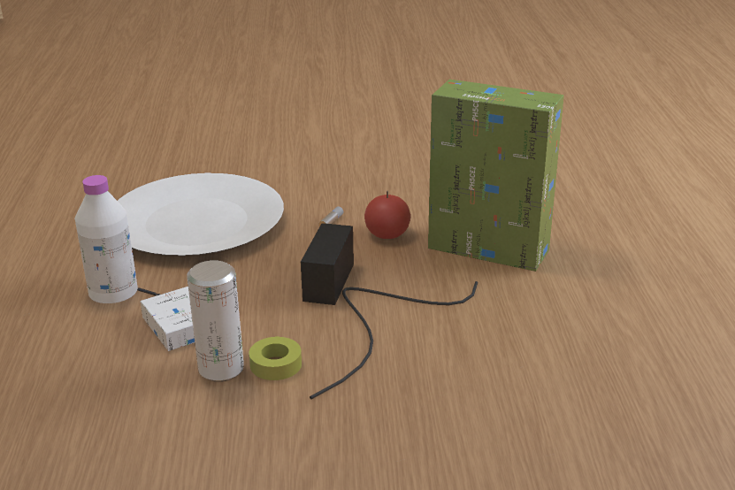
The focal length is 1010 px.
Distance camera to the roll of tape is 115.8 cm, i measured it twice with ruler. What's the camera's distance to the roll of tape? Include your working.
Distance = 115.8 cm, as given
Answer: 115.8 cm
